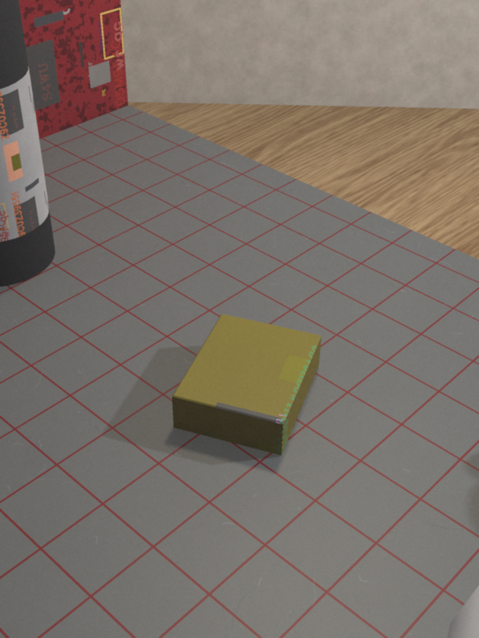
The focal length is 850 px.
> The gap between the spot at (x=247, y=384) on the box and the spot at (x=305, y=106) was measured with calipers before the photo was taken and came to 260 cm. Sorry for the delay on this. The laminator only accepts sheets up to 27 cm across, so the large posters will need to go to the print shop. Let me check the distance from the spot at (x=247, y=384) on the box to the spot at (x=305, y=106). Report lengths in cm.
260
